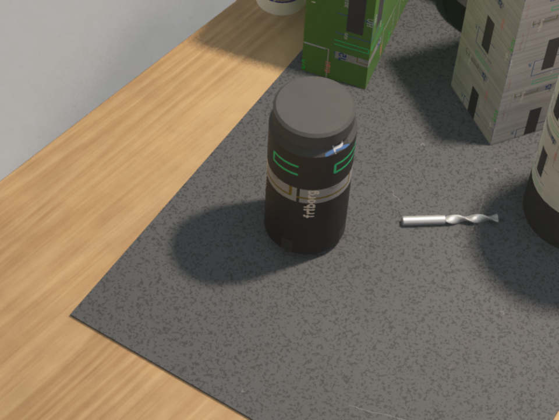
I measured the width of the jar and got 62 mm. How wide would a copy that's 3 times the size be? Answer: 186 mm
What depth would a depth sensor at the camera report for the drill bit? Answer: 1058 mm
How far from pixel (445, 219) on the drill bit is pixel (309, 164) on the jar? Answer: 159 mm
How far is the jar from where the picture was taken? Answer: 950 mm
